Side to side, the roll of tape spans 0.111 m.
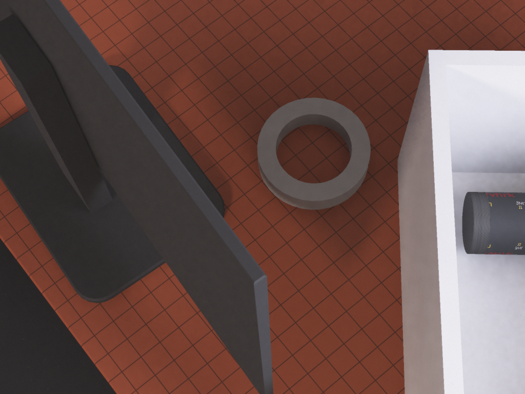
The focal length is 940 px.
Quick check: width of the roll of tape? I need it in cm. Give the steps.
Physical size ~ 11.1 cm (as stated)
So the width is 11.1 cm.
